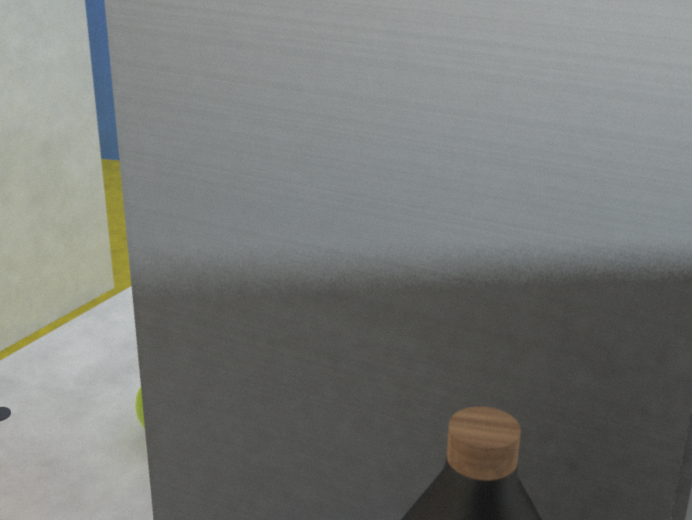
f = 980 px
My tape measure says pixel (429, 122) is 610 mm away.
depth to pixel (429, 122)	610 mm
